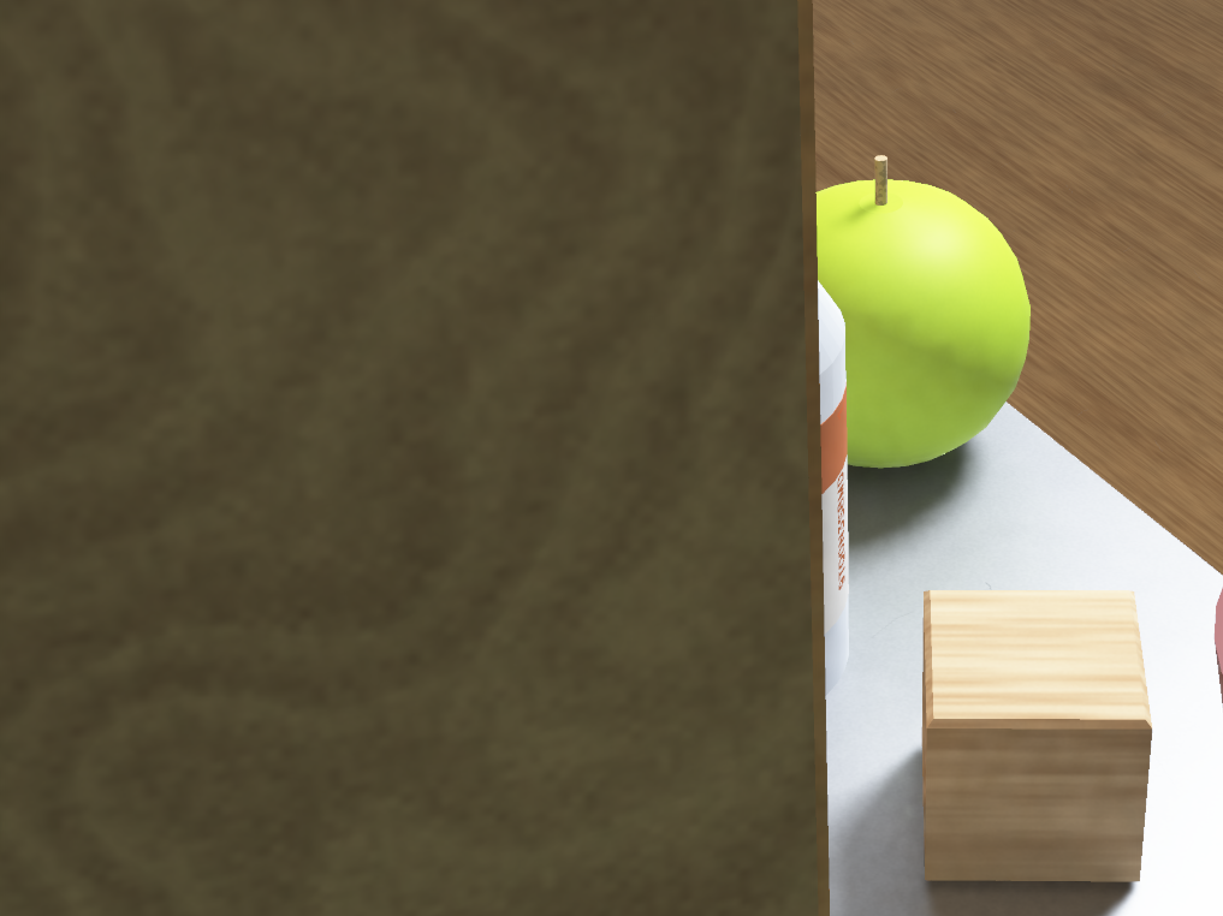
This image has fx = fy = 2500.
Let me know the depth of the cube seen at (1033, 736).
around 0.41 m
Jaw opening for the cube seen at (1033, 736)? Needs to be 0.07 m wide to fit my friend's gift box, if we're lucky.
around 0.04 m
